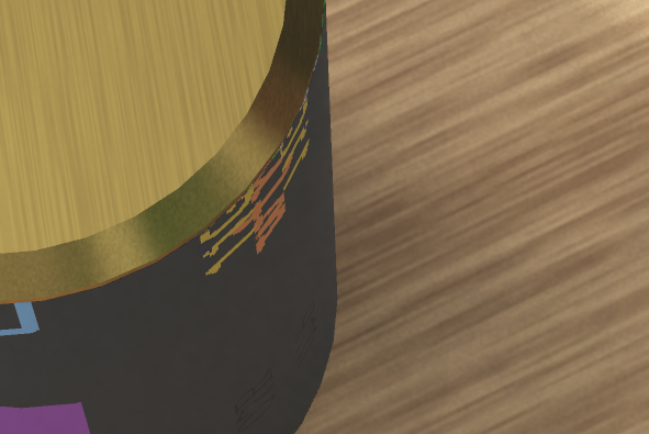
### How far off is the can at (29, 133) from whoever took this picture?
13.5 in or so.

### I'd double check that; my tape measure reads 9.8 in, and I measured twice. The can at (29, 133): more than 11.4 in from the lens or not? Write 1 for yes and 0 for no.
0

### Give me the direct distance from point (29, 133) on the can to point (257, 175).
It comes to 0.7 in.

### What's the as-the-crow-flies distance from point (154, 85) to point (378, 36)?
Straight line: 3.6 in.

